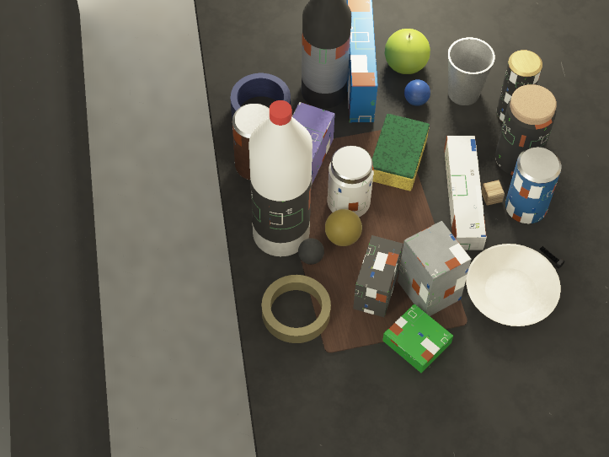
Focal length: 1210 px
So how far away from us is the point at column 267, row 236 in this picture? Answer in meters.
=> Approximately 1.8 m
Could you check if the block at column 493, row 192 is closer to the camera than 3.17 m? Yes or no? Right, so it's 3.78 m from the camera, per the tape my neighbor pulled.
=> No
